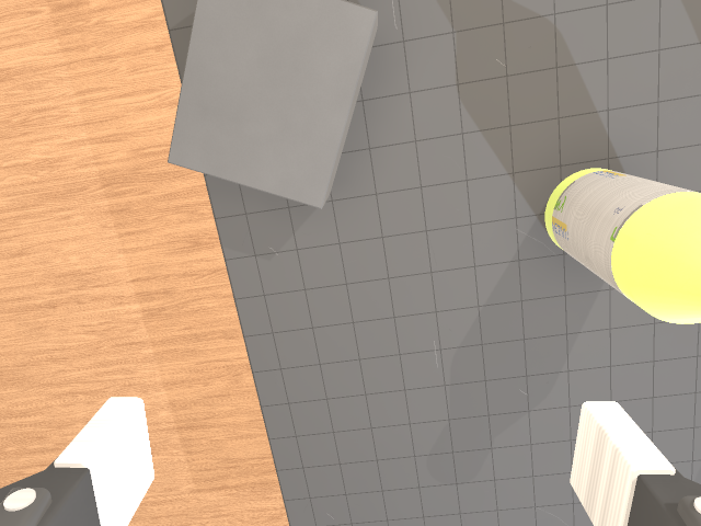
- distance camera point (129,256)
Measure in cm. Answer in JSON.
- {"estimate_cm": 130}
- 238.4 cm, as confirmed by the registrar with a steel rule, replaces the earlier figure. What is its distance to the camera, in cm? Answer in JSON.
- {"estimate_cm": 238.4}
